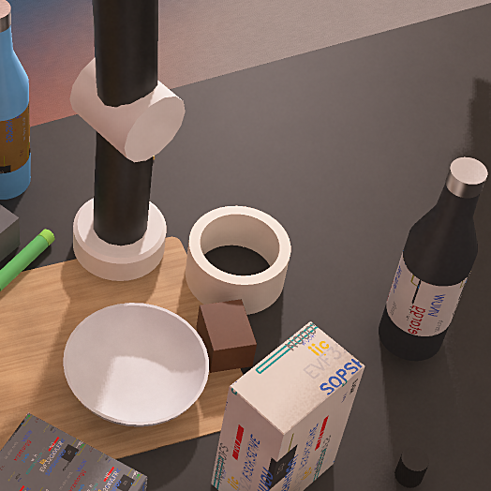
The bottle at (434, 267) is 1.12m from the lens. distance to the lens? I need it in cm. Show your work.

Depth: about 112.0 cm, as given
Answer: 112.0 cm
